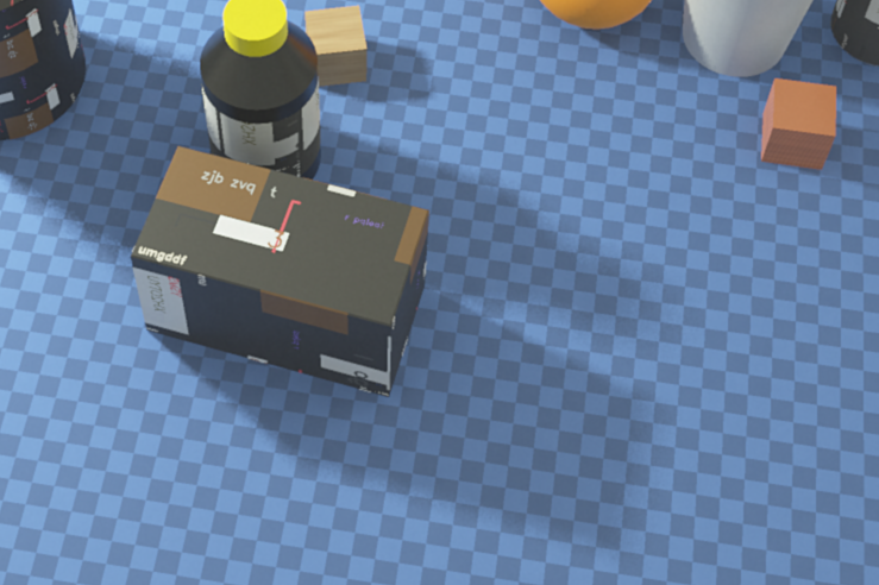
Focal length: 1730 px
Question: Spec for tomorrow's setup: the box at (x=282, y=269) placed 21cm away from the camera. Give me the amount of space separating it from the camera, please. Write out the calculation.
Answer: Actual size ≈ 9.4 cm
Edge pixels: (253, 359), (303, 178)
Apparent size = √((303 − 253)² + (359 − 178)²) = 188 px
Distance from the camera = focal length × actual size ÷ apparent size = 1730 × 9.4 ÷ 188 = 86.5 cm
